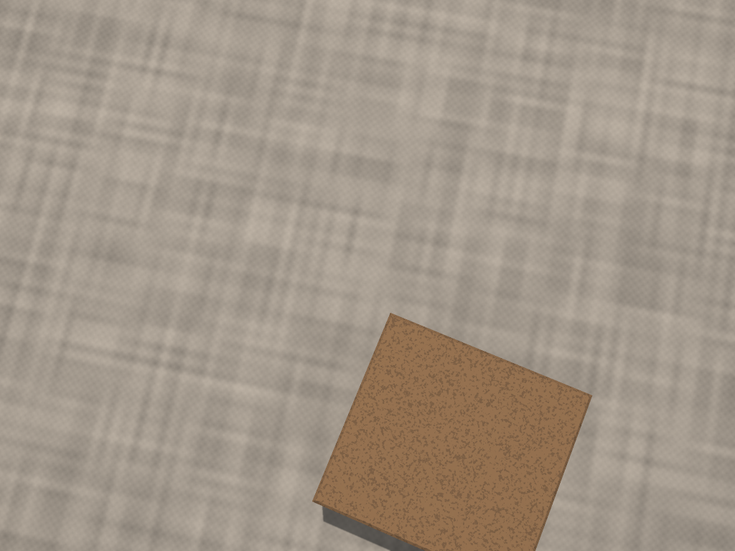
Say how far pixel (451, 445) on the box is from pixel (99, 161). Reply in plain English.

In the real scene, pixel (451, 445) on the box and pixel (99, 161) are separated by 6.1 inches, point to point.

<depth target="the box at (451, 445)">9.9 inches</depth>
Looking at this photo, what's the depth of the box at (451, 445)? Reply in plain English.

Relative to the camera, the box at (451, 445) sits at a depth of 9.9 inches.

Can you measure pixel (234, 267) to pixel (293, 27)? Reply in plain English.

From pixel (234, 267) to pixel (293, 27) it is 3.8 inches.

